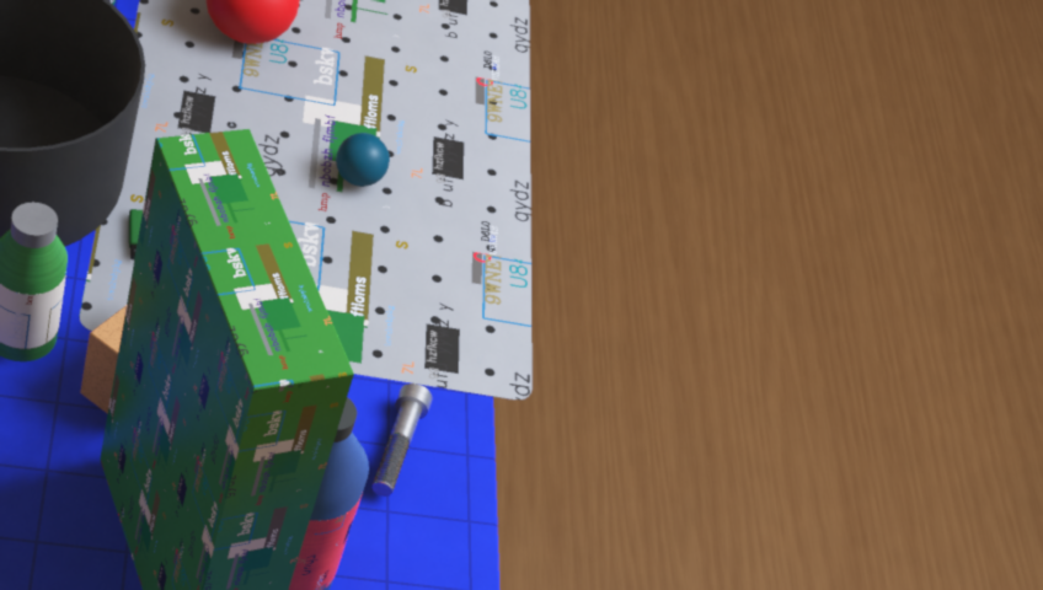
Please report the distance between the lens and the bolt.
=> 58 inches
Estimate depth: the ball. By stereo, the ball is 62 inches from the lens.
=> 62 inches
